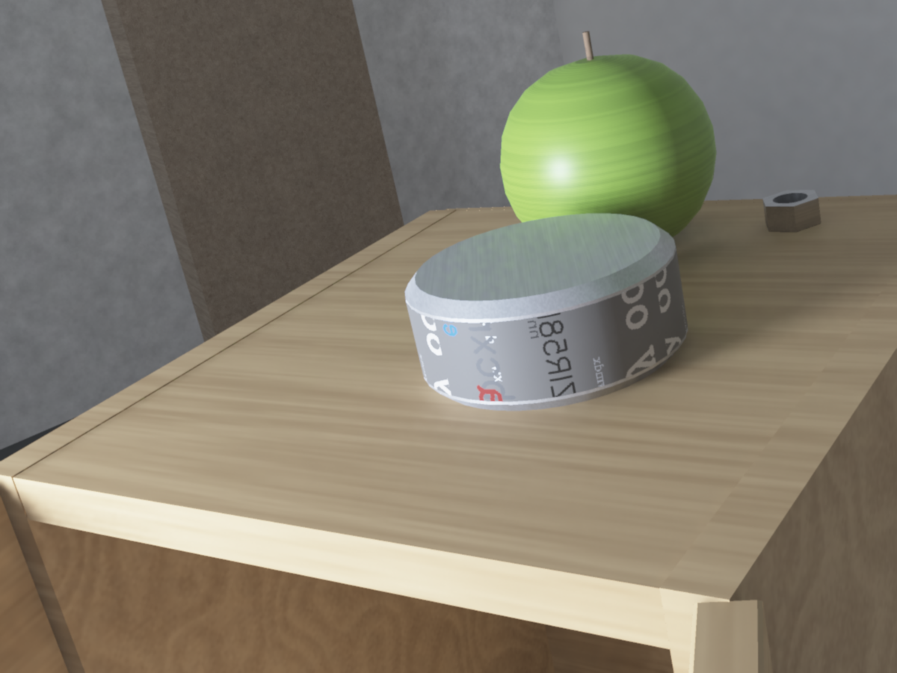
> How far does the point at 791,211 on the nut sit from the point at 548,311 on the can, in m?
About 0.154m apart.
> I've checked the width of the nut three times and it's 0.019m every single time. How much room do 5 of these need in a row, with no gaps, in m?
That comes to 0.095m.
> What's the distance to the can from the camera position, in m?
0.33m.
